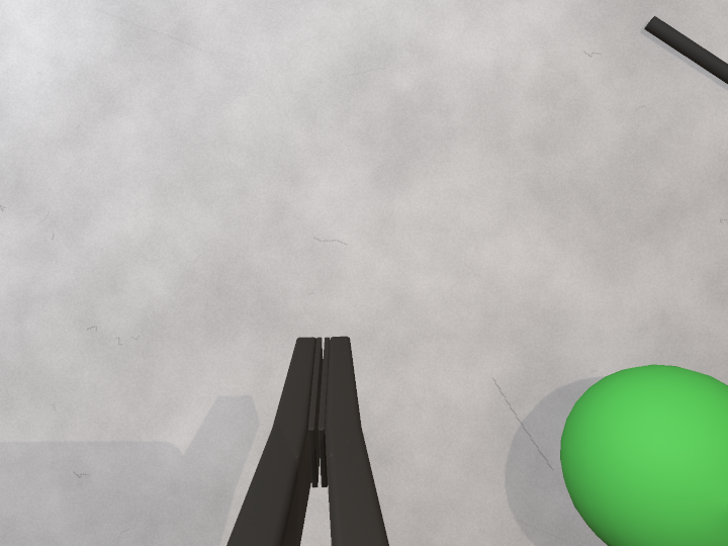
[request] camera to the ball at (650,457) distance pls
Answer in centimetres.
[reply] 15.3cm
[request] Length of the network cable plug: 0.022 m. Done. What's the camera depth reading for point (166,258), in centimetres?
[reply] 22.2cm
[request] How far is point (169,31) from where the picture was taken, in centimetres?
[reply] 22.5cm
